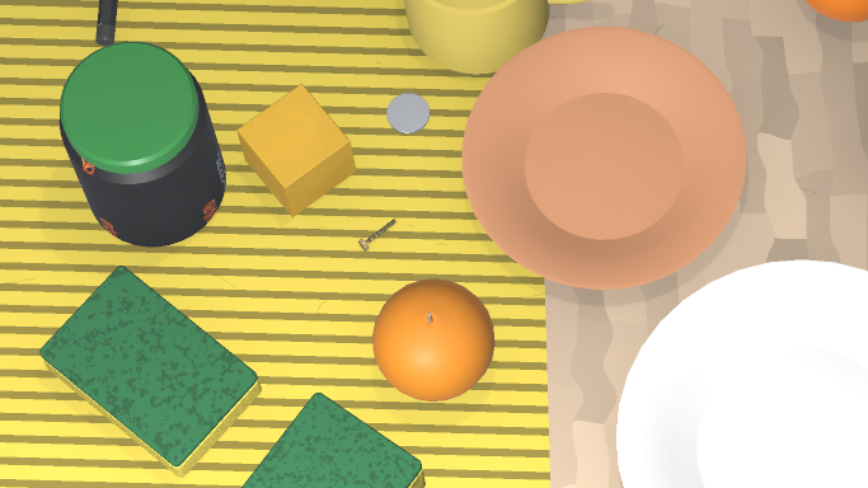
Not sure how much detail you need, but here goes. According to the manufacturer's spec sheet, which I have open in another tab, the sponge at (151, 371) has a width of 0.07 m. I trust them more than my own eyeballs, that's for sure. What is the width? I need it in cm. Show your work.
True size ≈ 7.0 cm, as given
No estimate is needed, so the answer is 7.0 cm.
